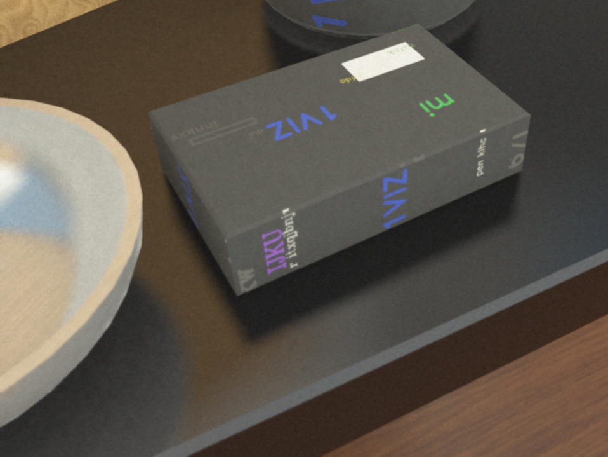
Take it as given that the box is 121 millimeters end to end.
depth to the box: 261 millimeters
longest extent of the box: 121 millimeters
